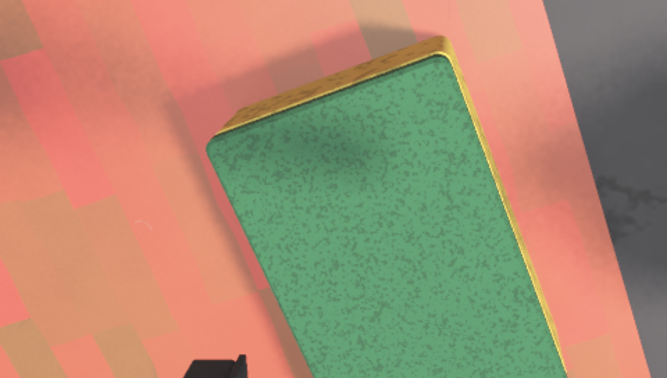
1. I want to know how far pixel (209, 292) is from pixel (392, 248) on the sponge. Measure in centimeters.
7.3 cm
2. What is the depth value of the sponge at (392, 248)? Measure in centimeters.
21.5 cm
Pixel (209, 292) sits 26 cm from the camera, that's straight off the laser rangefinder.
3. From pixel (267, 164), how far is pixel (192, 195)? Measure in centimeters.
4.9 cm
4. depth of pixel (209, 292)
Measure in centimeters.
26 cm
